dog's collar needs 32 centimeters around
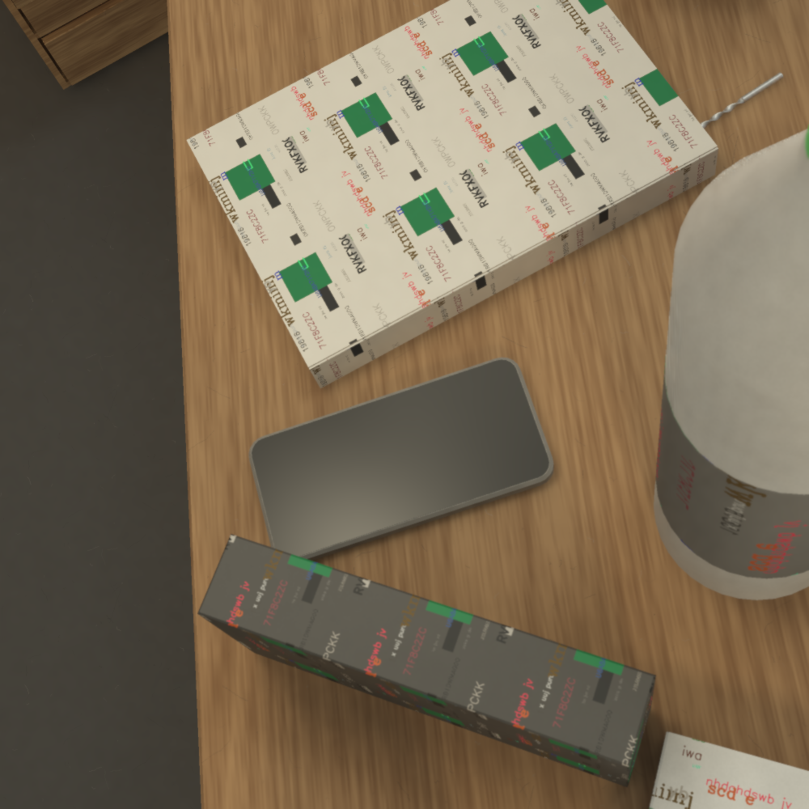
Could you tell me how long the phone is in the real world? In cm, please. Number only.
14.1

